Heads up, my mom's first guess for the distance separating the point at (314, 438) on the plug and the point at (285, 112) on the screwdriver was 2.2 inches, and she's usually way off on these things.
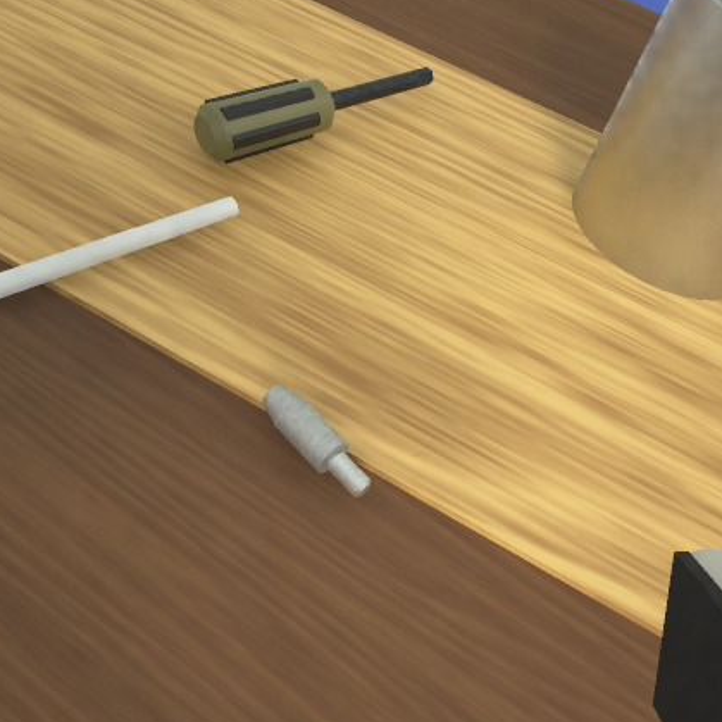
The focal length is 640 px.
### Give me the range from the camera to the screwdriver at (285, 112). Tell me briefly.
It's 8.9 inches away.

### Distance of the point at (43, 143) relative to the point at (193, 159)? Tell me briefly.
Close to 1.8 inches.

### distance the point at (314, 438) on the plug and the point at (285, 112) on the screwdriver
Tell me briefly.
They're about 5 inches apart.

